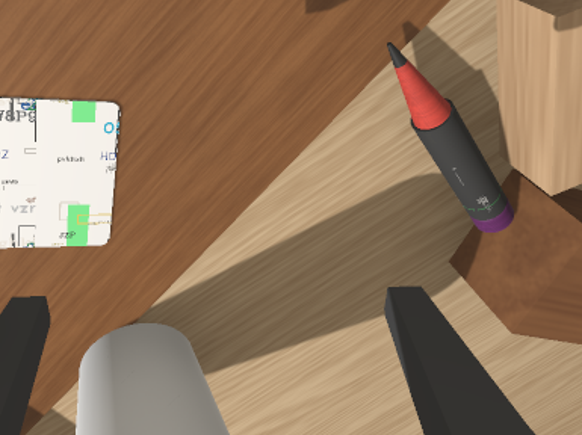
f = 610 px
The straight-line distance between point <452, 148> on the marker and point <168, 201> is 9.9 centimeters.
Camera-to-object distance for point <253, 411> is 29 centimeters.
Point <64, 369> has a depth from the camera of 23.2 centimeters.
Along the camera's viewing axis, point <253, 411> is 29 centimeters out.
